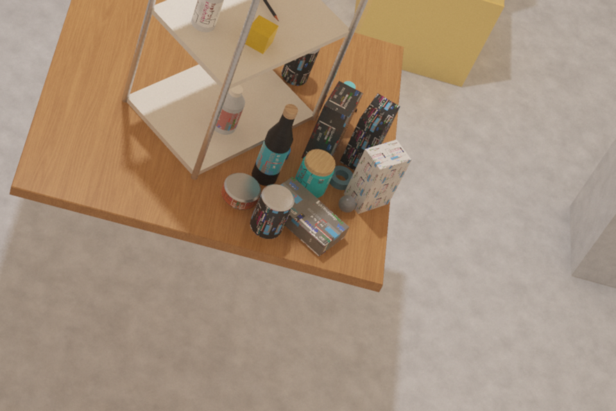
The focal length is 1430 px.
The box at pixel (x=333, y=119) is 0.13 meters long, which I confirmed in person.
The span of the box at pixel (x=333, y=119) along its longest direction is 0.13 meters.
